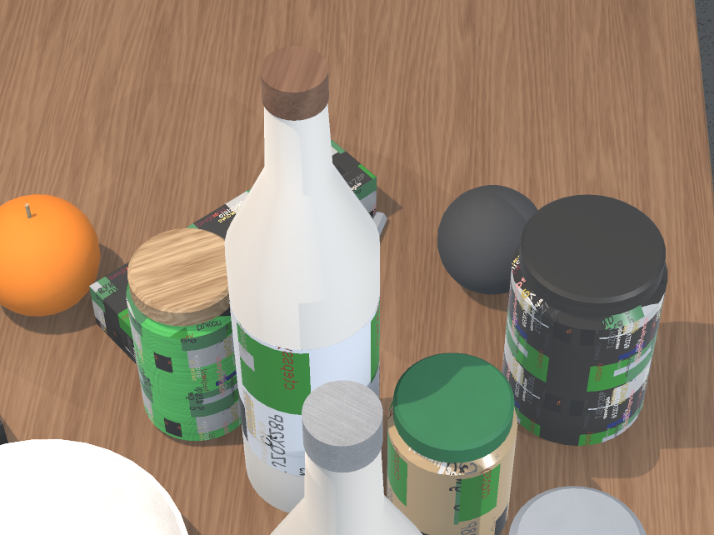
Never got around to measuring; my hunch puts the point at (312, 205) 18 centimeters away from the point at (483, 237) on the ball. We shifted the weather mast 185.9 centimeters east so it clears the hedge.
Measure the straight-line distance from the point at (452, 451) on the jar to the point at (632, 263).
14.2 centimeters.
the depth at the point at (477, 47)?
121.3 centimeters.
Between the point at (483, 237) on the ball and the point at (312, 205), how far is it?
23.8 centimeters.
